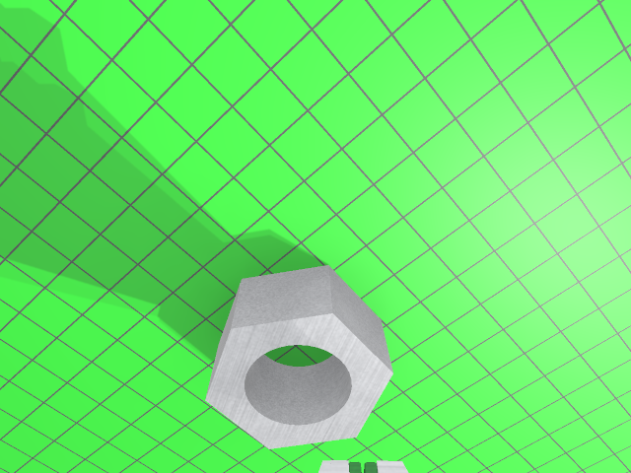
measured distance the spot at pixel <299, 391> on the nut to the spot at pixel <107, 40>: 9.3cm.
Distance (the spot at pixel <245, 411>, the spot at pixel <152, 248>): 4.5cm.
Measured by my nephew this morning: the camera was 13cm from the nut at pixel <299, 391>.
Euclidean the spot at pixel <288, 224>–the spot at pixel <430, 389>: 6.8cm.
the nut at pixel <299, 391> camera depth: 13cm.
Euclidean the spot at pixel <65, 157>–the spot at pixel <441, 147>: 8.5cm.
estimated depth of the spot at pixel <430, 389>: 14.4cm.
